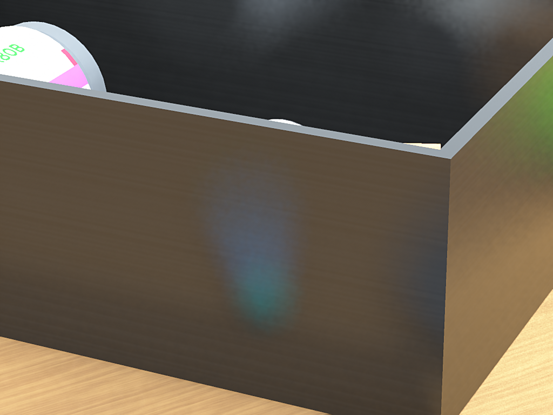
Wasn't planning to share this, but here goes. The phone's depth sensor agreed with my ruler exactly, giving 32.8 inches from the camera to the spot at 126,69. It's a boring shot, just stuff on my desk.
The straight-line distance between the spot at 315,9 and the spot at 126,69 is 3.9 inches.
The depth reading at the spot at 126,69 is 32.8 inches.
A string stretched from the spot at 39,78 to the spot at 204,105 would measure 4.5 inches.
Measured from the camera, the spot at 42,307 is 25.2 inches away.
